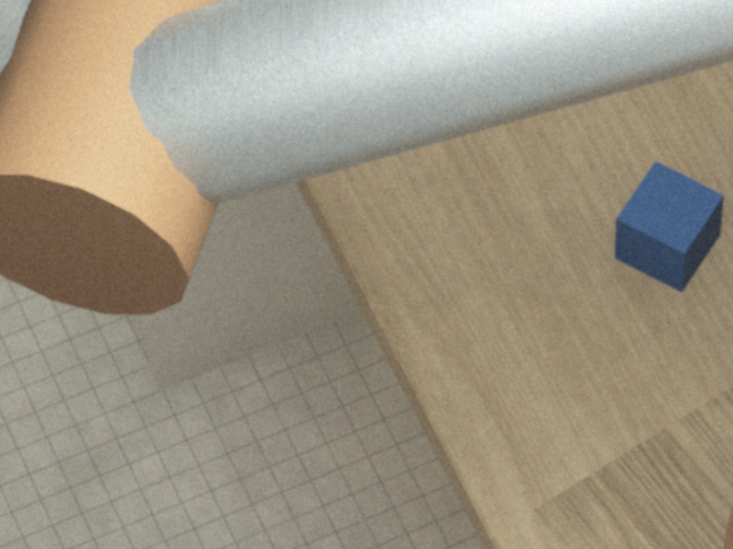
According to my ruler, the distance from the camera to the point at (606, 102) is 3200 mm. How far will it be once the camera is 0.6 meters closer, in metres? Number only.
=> 2.6
